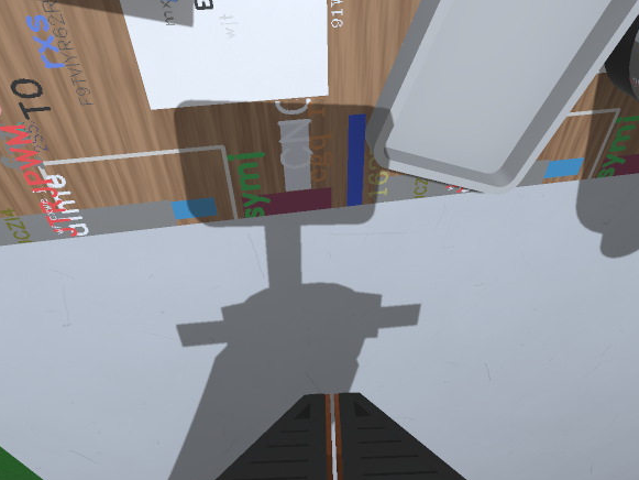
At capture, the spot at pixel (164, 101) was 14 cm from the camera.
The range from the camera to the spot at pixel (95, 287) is 18.5 cm.
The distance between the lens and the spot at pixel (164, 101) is 14 cm.
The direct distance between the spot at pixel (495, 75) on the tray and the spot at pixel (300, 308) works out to 12.7 cm.
